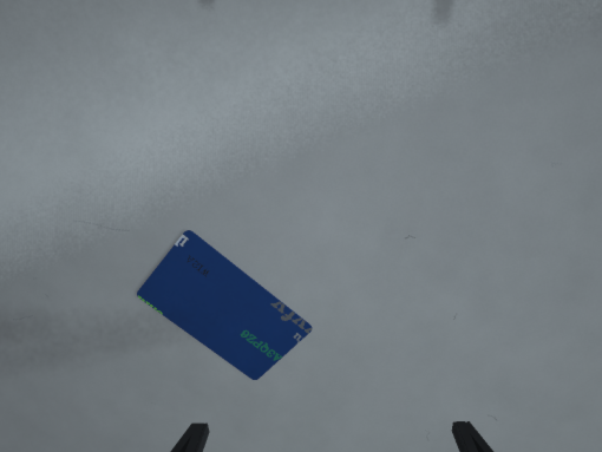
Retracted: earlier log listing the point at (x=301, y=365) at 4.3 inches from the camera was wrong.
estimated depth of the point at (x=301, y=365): 8 inches
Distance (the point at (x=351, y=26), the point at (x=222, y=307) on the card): 5.9 inches
